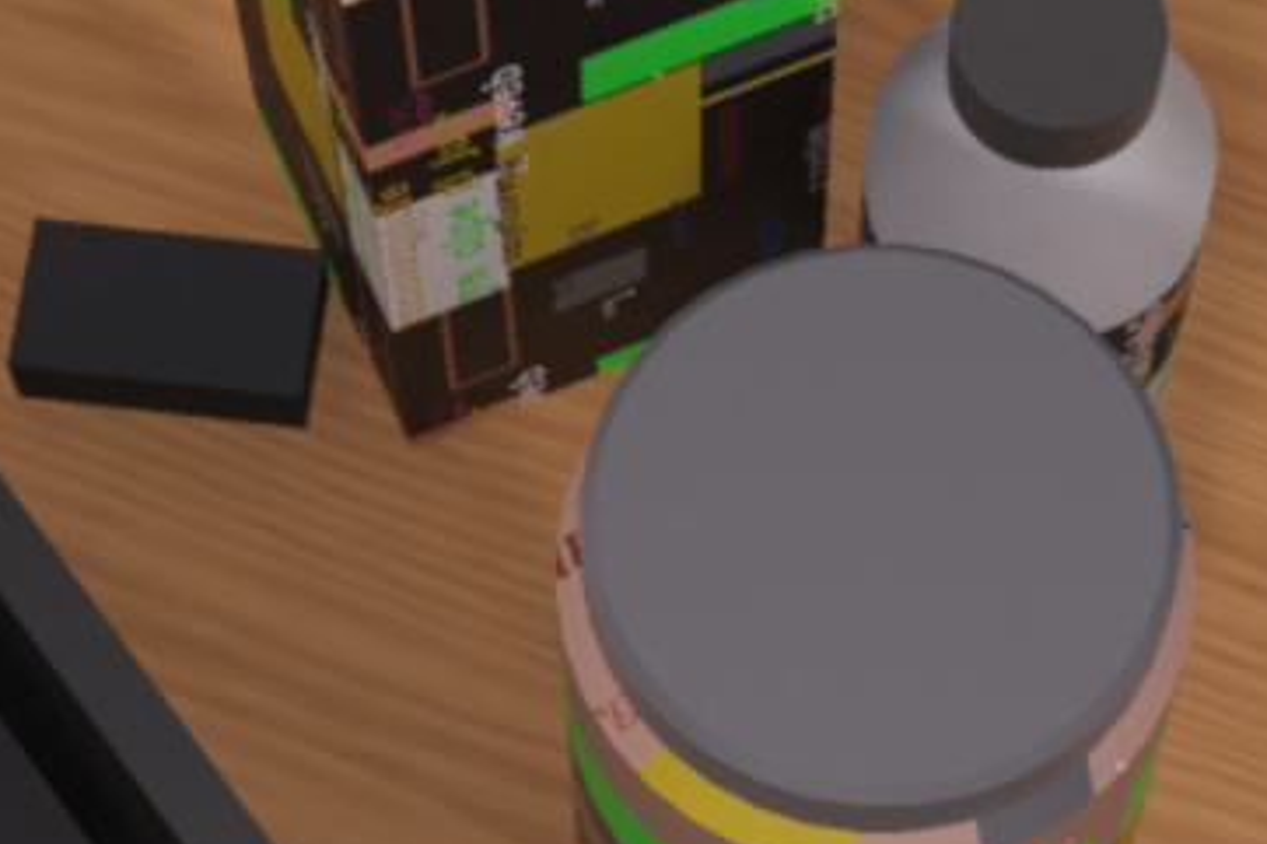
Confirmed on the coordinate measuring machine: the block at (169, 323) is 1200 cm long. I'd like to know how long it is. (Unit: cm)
About 4.7 cm, going by the photo. Is 1200 cm a typo?
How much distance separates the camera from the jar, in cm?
~58.8 cm
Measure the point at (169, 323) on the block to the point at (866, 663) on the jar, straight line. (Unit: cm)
~19.1 cm
